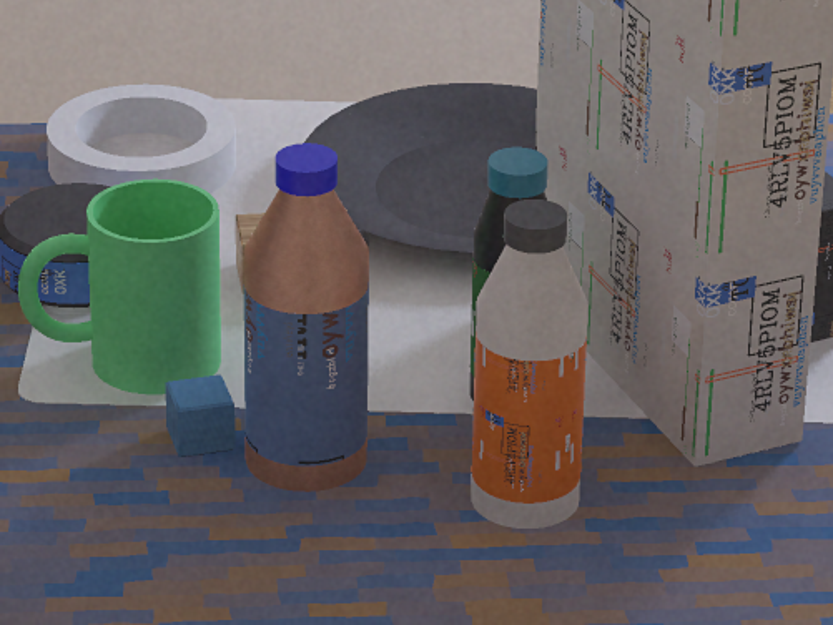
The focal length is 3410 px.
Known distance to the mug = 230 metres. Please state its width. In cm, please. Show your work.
230 metres can't be right, so I'll go by the picture.
Depth ~ 175.1 cm
Edge pixels: (19, 286), (218, 286)
Size in pixels = 218 - 19 = 199 px
Physical size = depth * size in pixels / focal length = 175.1 * 199 / 3410 = 10.2 cm
